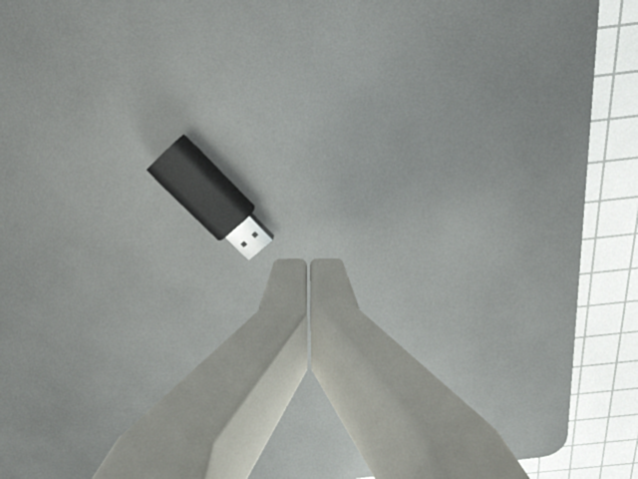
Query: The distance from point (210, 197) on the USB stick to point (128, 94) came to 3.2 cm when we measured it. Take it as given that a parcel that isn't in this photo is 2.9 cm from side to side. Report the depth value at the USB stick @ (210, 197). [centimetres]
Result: 11.8
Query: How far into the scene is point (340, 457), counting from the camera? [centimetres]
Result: 16
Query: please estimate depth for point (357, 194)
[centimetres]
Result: 12.6
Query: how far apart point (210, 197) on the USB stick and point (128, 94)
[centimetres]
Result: 3.2
